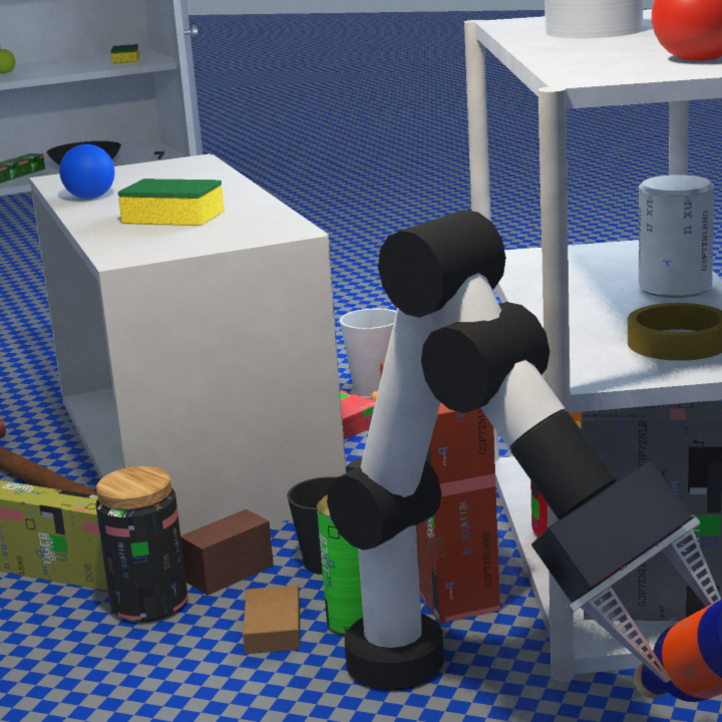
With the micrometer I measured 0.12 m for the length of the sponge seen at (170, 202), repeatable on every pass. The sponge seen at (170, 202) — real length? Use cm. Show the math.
True size = 12.0 cm (given)
So the length is 12.0 cm.
